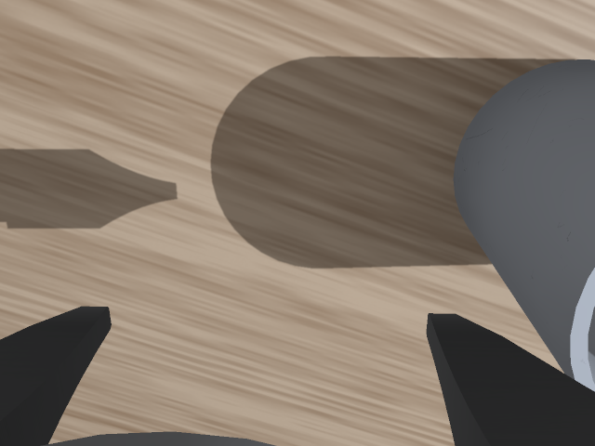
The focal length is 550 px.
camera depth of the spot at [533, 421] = 72 mm.
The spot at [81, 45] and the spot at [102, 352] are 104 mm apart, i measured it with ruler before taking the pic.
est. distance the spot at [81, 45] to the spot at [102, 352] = 104 mm.
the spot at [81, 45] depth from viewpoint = 155 mm.
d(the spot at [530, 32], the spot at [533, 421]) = 117 mm.
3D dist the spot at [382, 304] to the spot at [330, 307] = 17 mm.
